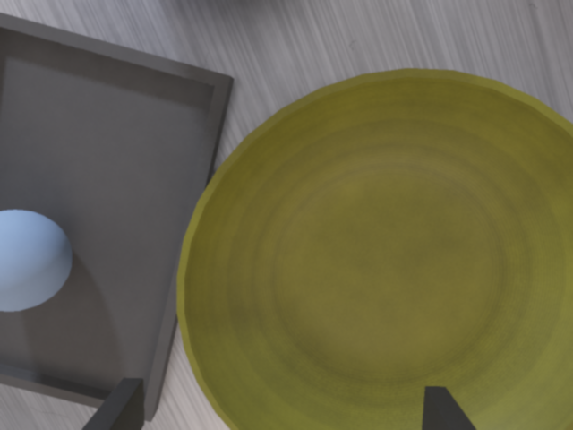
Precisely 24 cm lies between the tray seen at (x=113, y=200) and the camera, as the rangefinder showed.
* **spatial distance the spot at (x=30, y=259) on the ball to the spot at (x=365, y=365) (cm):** 19.3
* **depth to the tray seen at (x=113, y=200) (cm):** 24
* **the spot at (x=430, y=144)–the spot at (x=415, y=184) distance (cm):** 2.5
